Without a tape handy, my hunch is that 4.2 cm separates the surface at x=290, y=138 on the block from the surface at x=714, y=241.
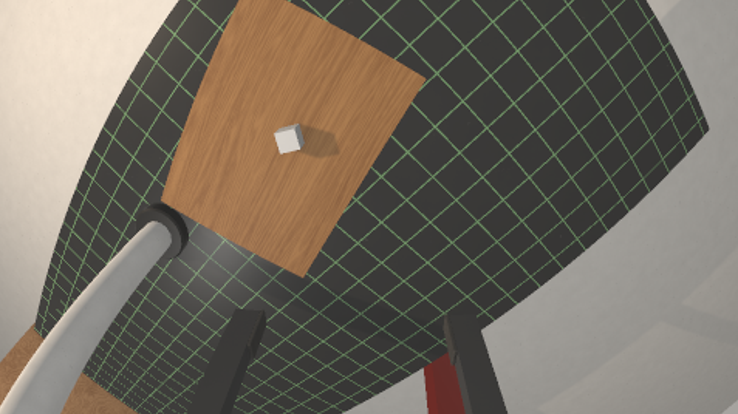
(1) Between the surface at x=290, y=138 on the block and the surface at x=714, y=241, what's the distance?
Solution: I get 207.5 cm.
